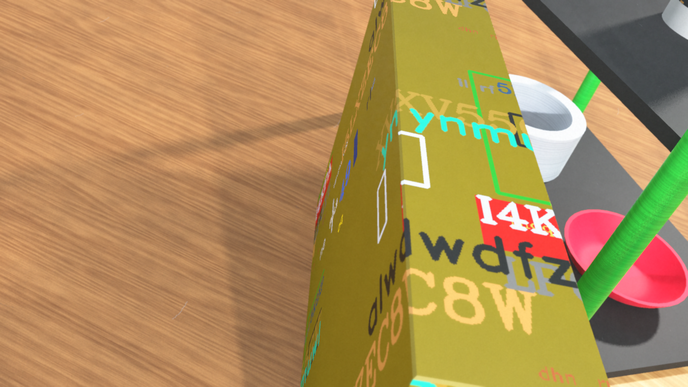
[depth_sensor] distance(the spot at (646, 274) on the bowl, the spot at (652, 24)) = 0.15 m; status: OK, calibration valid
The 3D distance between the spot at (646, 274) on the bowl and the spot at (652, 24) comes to 0.15 m.
